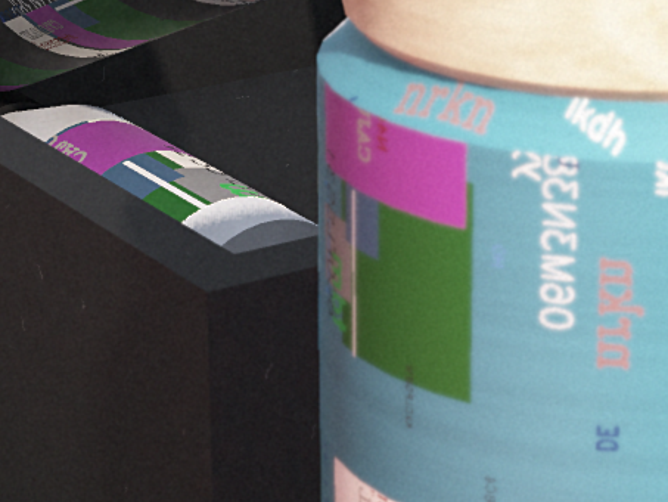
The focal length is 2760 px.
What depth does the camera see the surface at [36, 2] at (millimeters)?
It's 548 mm away.
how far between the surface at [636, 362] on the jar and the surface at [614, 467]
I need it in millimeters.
About 13 mm, straight-line.
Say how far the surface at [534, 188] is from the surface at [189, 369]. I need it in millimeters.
It comes to 131 mm.
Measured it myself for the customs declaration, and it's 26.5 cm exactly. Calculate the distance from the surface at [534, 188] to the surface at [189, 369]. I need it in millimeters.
It comes to 265 mm.
